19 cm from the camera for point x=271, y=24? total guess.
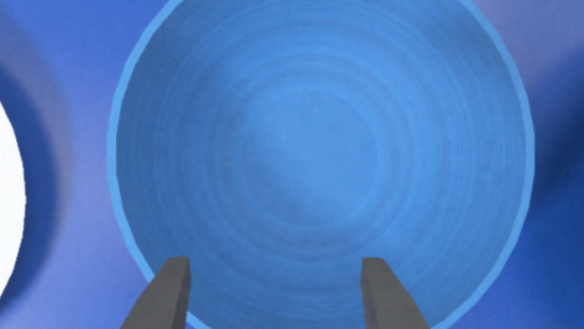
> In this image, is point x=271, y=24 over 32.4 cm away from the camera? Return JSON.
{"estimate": false}
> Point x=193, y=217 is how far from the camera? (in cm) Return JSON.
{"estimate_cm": 23.6}
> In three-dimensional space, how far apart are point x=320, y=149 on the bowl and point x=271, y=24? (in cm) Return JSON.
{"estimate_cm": 5.6}
